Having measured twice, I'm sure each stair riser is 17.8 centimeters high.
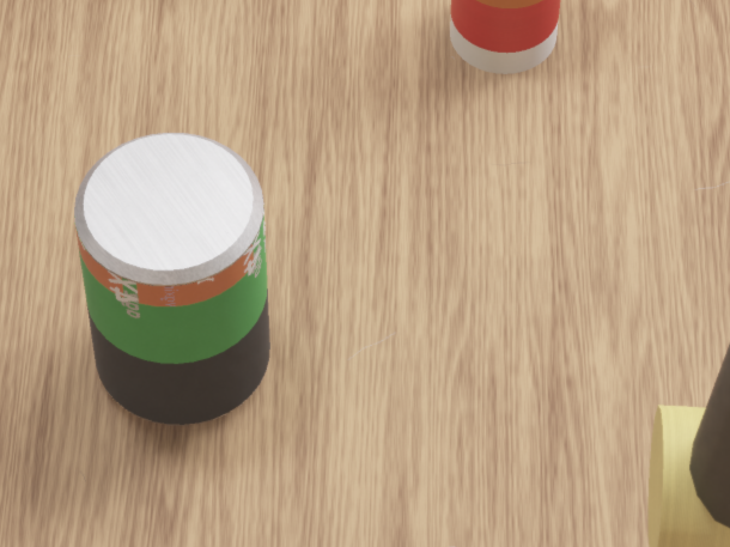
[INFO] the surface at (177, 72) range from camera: 116.3 centimeters
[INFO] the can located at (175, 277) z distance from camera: 96.5 centimeters
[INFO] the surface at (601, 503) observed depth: 103.3 centimeters
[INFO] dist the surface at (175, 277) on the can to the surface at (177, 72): 21.9 centimeters
